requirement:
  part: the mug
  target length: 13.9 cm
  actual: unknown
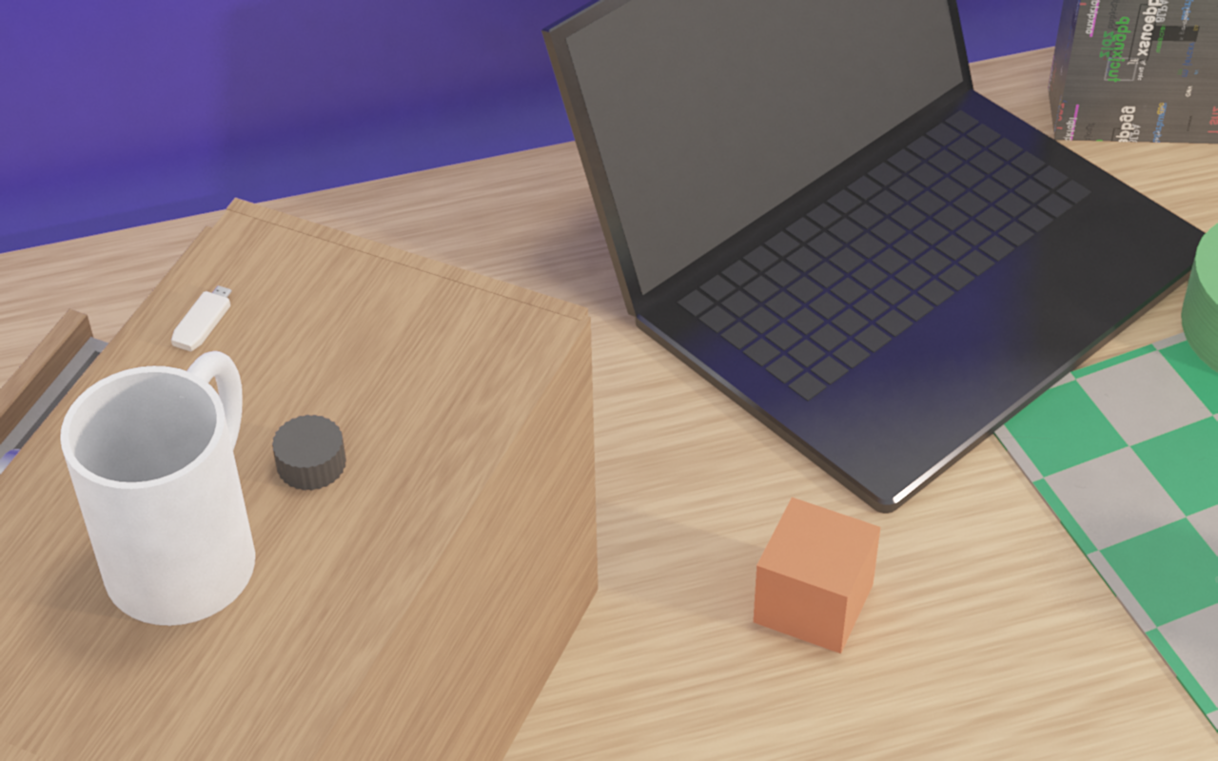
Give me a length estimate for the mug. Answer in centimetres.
11 cm
